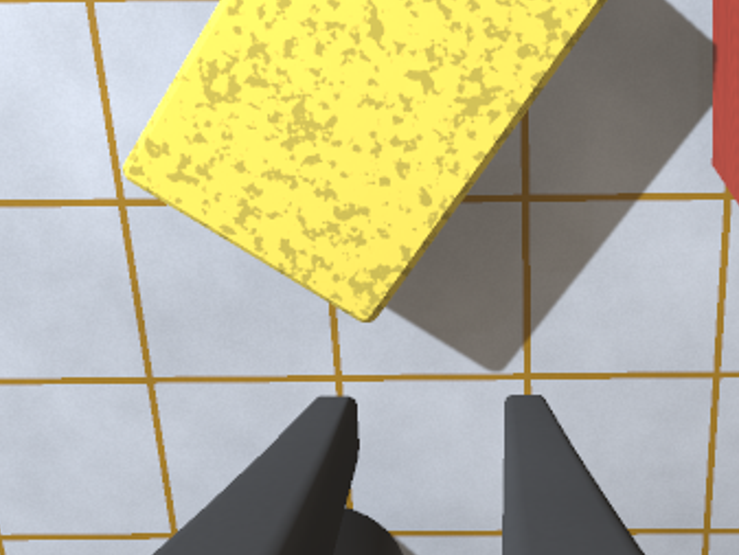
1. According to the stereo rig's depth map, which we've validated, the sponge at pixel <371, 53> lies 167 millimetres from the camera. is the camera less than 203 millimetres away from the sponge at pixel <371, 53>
Yes.
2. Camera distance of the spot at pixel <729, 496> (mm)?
230 millimetres.
